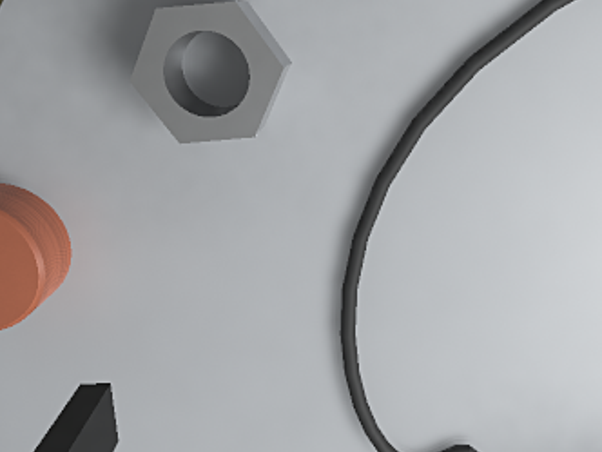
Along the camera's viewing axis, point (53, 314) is 24.6 cm out.
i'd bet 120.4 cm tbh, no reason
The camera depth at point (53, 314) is 24.6 cm.
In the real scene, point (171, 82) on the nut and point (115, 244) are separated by 6.4 cm, point to point.
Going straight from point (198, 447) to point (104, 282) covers 7.2 cm.
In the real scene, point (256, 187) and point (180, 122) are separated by 3.7 cm, point to point.
